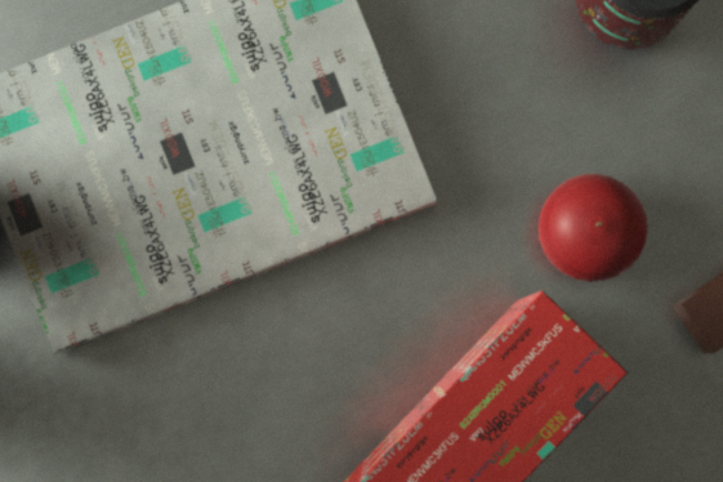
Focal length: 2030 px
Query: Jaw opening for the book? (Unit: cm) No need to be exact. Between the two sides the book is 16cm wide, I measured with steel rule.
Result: 16cm wide.
